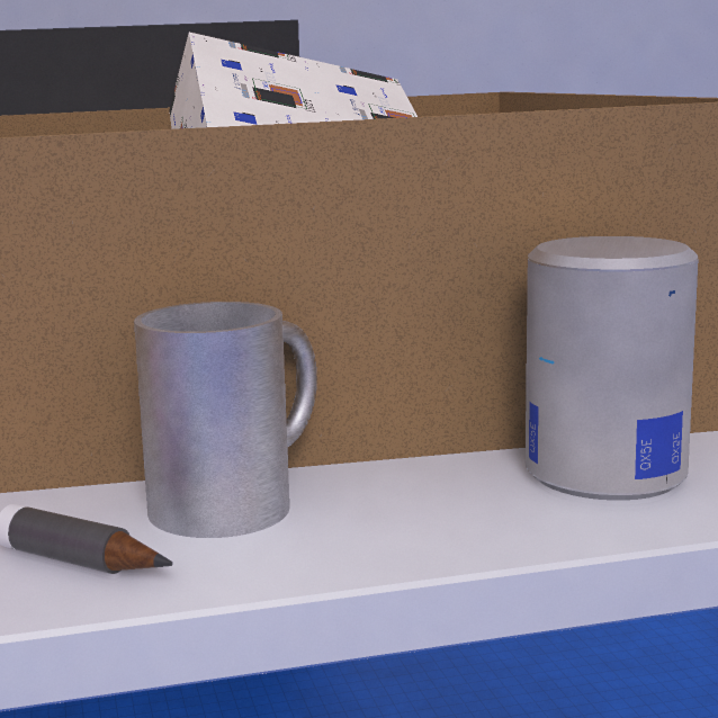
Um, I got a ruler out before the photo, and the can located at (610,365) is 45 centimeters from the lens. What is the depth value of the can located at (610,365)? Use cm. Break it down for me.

Distance from the camera = 45.0 cm, as given
So the depth is 45.0 cm.
